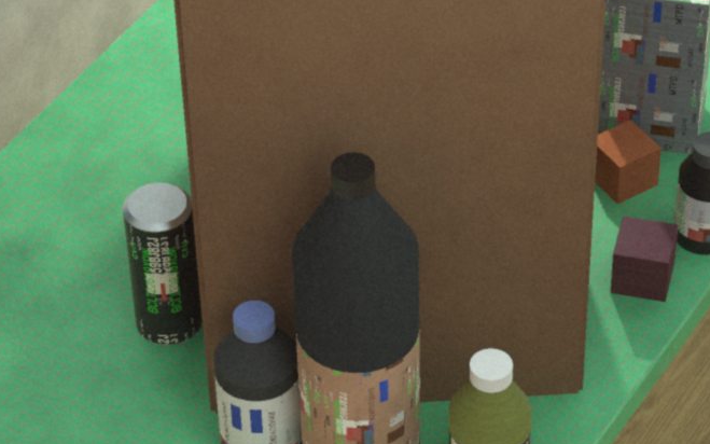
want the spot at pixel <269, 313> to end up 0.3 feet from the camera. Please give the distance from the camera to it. Maybe 6.3 feet.
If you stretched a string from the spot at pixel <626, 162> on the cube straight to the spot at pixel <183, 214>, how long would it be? Close to 1.3 feet.
